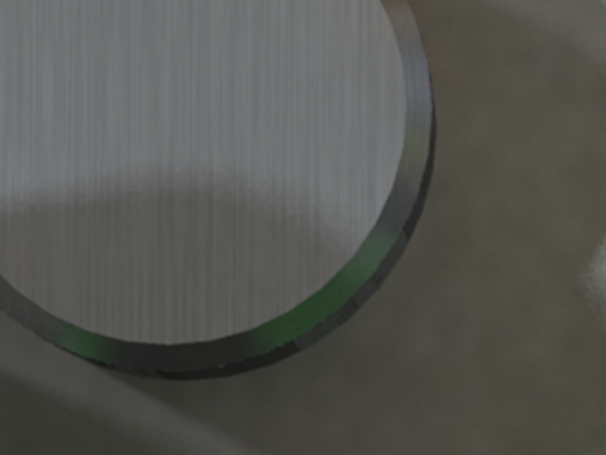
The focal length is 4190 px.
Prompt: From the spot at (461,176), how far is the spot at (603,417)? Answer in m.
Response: Roughly 0.048m

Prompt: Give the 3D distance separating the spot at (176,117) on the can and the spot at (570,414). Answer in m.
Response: Roughly 0.087m

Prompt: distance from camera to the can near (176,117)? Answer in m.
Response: Roughly 0.682m

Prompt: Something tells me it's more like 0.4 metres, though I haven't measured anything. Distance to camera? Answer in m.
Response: Roughly 0.682m

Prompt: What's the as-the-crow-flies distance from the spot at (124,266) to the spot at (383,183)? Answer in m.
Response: Roughly 0.044m

